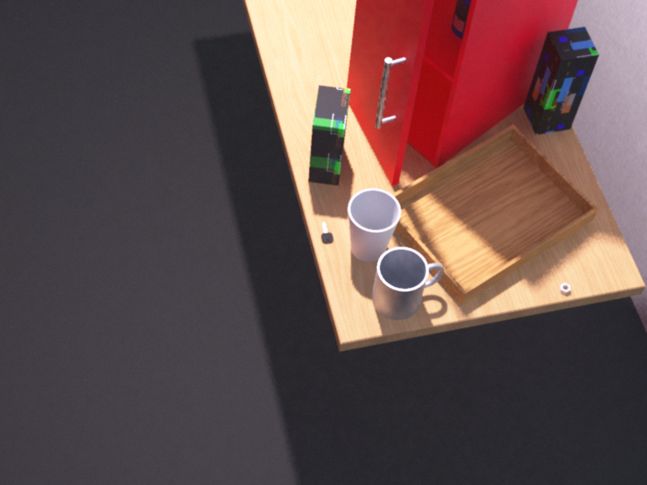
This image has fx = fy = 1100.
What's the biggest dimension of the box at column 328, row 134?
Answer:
0.18 m
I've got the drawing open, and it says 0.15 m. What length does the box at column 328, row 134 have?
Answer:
0.15 m
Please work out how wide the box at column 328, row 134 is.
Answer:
0.05 m
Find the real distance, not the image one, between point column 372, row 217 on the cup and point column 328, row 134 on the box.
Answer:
0.13 m
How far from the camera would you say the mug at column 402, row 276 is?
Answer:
1.55 m
